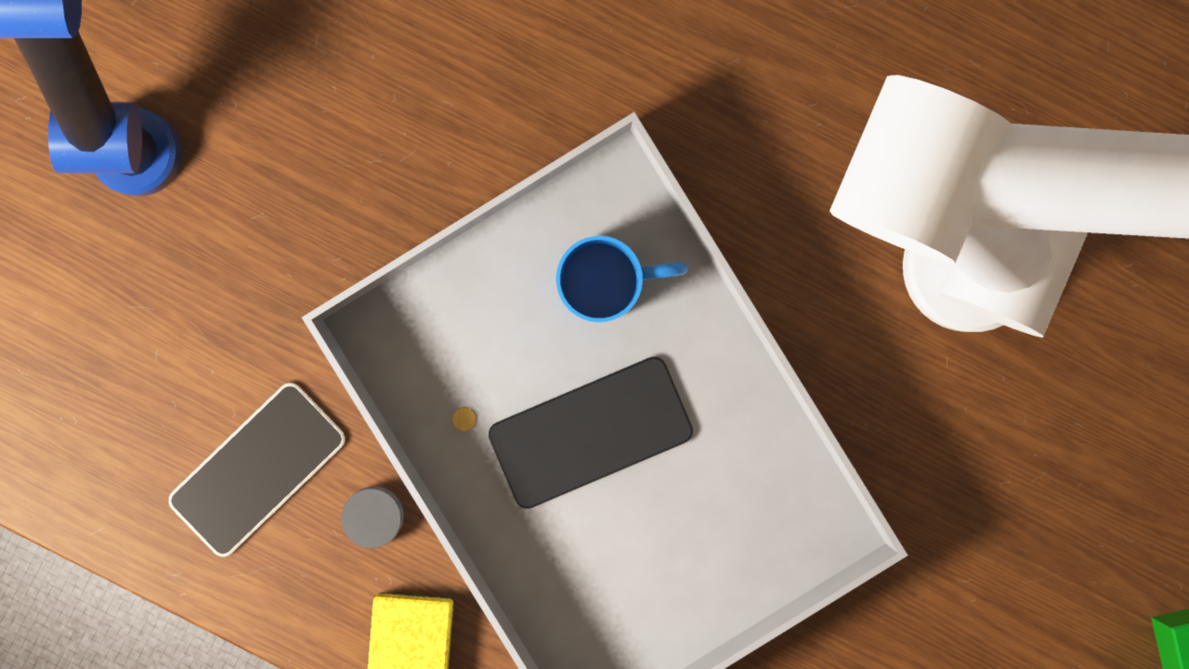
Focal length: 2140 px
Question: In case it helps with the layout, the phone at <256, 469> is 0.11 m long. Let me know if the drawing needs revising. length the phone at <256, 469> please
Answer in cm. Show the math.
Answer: True size ≈ 11.0 cm (your figure)
So the length is 11.0 cm.
